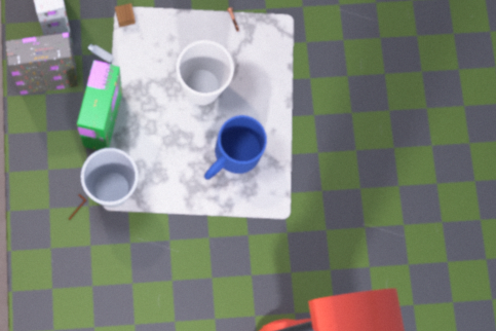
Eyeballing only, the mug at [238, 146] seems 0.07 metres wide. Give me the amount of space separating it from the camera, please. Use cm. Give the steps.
Physical size ≈ 6.8 cm
Opposite edges: (216, 144), (259, 158)
Apparent size = √((259 − 216)² + (158 − 144)²) = 45 px
Focal length ≈ 1140 px
Depth = focal length × physical size / apparent size = 1140 × 6.8 / 45 = 172.3 cm
